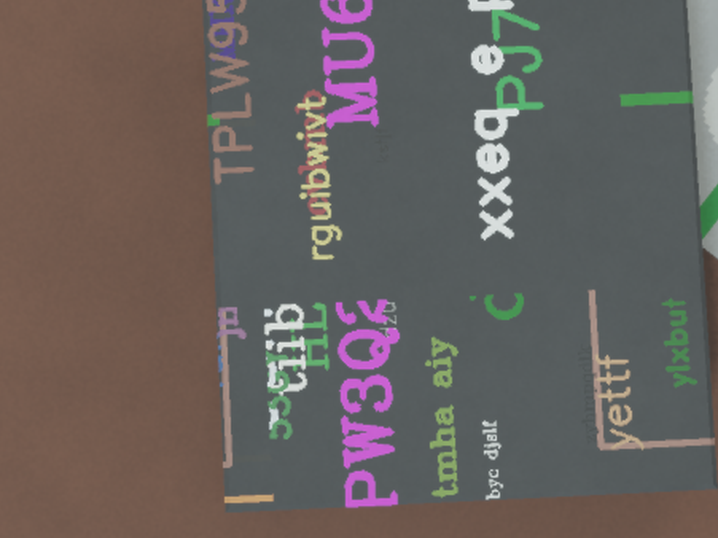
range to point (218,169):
0.363 m
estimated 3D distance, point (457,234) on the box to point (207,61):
0.046 m
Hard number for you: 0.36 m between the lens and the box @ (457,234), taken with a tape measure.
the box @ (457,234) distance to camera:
0.36 m
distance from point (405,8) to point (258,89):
0.025 m
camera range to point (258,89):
0.36 m
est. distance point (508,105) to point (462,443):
0.05 m
